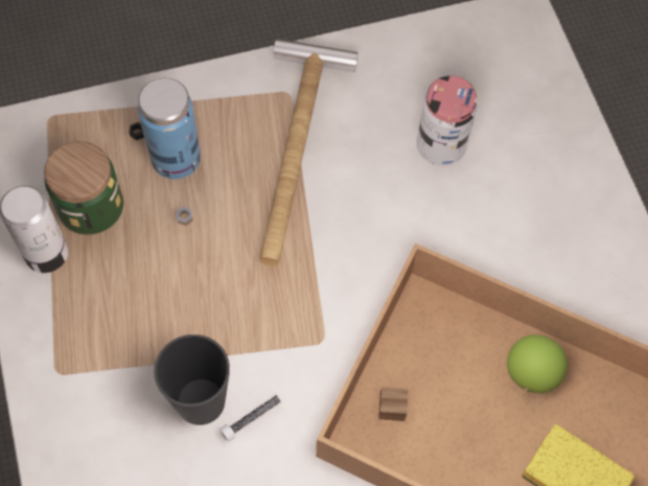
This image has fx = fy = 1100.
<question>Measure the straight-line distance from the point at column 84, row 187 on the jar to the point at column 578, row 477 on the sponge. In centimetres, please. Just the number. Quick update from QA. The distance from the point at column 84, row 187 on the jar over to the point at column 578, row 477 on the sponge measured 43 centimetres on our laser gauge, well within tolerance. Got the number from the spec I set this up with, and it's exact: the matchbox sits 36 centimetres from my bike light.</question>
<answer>43</answer>
